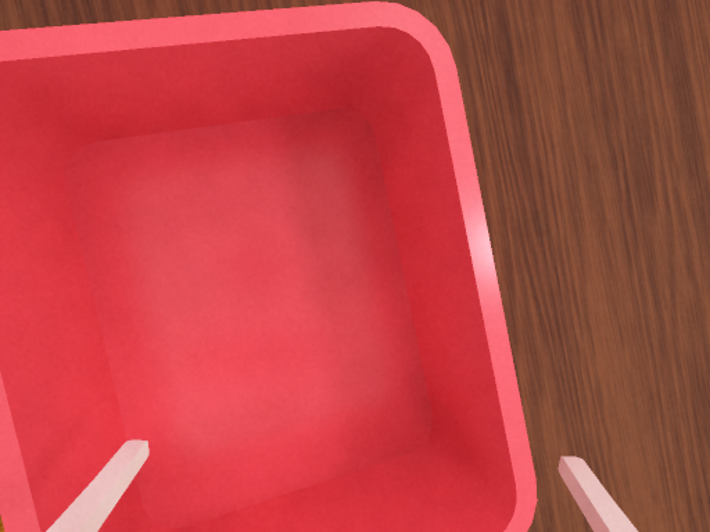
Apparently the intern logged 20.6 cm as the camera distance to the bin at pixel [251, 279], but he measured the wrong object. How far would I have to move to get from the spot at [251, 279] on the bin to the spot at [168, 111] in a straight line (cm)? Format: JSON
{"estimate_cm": 7.6}
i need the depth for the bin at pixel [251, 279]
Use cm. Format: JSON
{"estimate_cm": 19.2}
